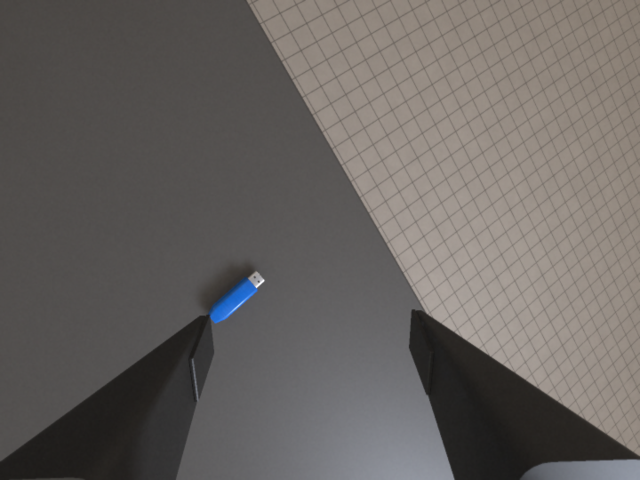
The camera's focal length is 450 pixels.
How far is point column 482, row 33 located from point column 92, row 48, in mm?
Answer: 1323 millimetres
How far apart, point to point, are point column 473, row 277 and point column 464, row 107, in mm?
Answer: 500 millimetres
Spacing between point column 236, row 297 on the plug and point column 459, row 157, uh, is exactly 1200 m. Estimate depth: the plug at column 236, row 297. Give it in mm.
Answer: 265 millimetres
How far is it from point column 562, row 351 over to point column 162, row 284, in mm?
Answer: 1548 millimetres
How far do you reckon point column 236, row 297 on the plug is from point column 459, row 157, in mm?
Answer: It looks closer to 1170 millimetres, so I'd double-check that 1200 m.
